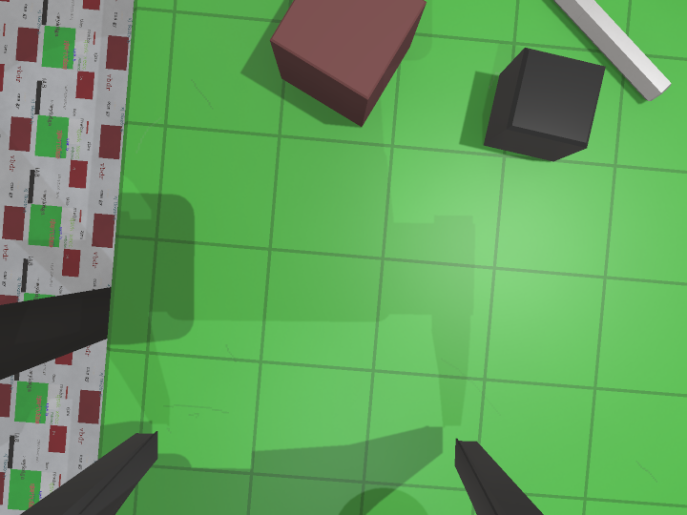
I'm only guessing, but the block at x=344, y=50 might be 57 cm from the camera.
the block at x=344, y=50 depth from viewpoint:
13 cm.
